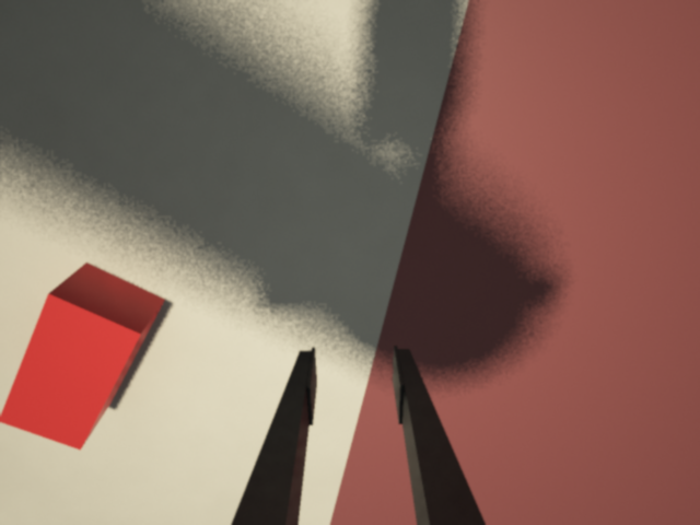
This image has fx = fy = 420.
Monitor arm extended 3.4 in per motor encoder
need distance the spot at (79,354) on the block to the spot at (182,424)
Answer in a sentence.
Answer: From the spot at (79,354) on the block to the spot at (182,424) it is 2.8 in.
